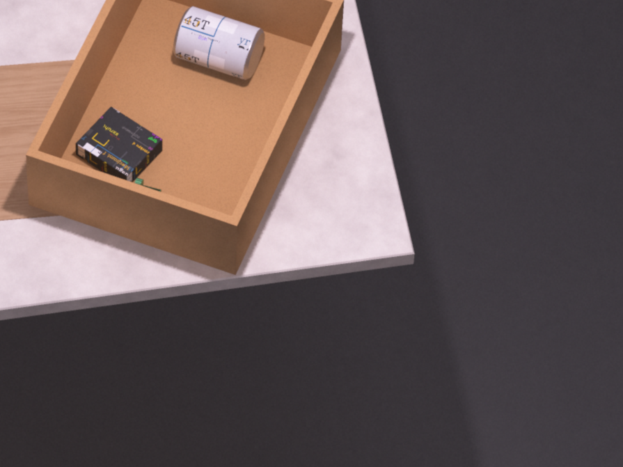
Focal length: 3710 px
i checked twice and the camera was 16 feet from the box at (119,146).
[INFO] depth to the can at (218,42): 16 feet
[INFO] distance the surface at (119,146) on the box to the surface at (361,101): 1 foot
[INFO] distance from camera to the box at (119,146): 16 feet
